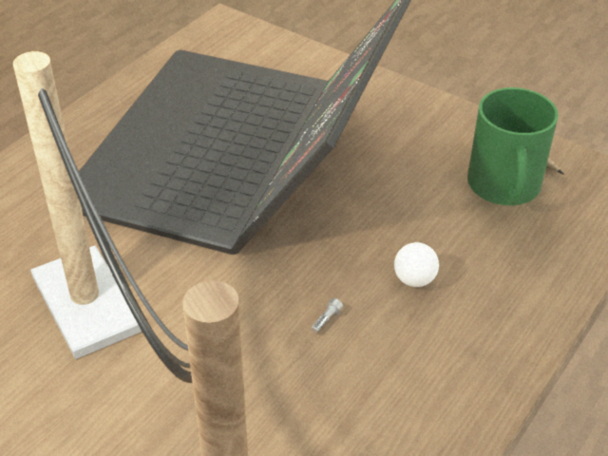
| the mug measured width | 3.1in |
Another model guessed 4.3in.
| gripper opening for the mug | 3.1in |
